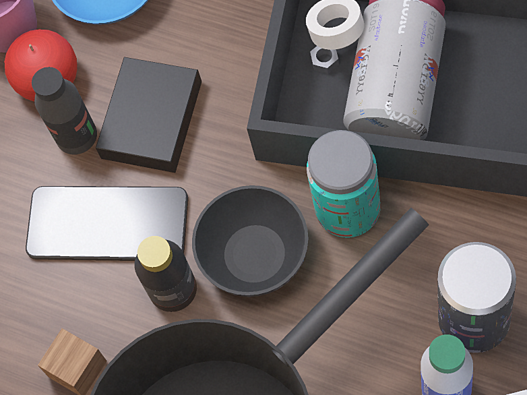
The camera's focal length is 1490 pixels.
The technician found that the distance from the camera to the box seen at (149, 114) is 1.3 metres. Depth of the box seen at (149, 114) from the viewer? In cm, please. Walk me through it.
Distance = 130.0 cm (your figure)
So the depth is 130.0 cm.
